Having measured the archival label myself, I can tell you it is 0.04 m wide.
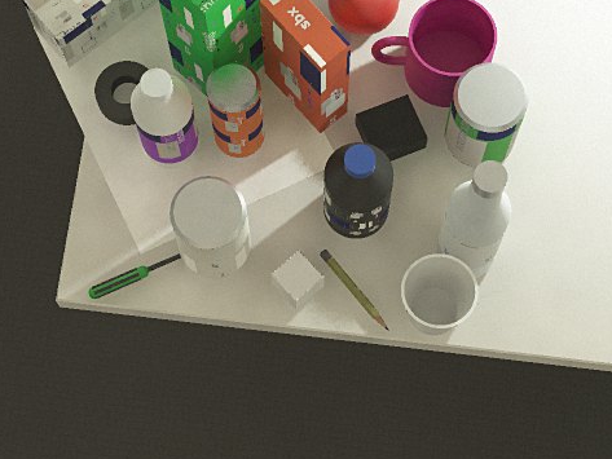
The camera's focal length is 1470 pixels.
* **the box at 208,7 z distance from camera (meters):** 1.35
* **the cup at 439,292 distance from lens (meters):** 1.5
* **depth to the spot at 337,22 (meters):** 1.56
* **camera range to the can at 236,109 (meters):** 1.42
